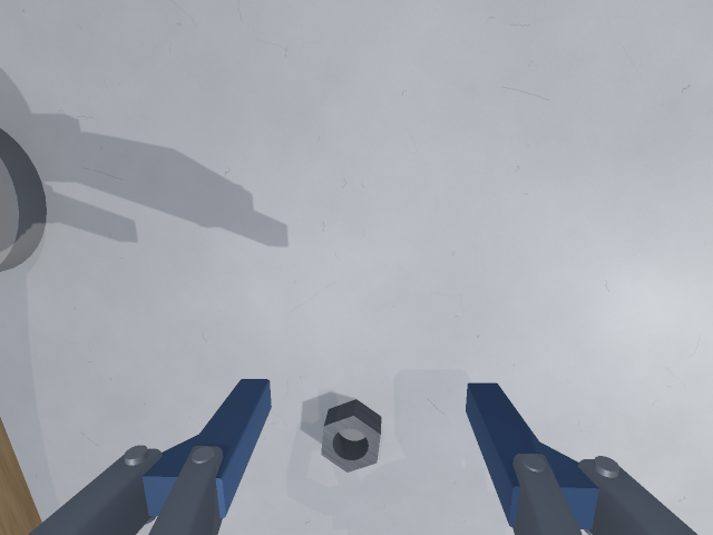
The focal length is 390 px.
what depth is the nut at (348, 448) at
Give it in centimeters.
~23 centimeters
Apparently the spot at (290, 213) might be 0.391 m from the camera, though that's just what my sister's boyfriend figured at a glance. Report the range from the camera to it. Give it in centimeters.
~20.9 centimeters
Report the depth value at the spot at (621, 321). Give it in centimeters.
~20.6 centimeters
